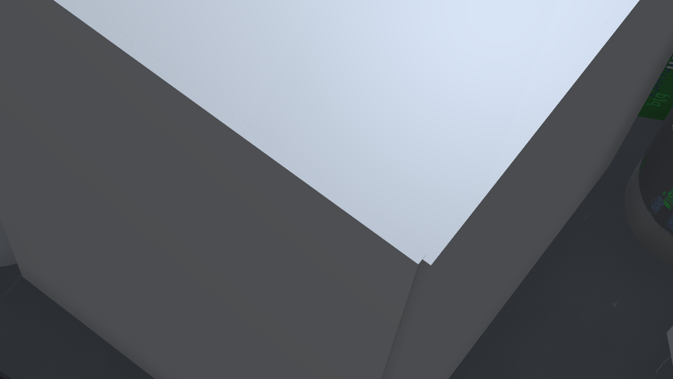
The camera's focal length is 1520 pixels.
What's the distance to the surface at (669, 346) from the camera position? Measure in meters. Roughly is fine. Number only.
0.98

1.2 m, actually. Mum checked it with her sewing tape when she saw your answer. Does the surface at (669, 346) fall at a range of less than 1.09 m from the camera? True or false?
False.

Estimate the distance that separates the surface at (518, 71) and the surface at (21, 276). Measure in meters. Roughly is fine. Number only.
0.63

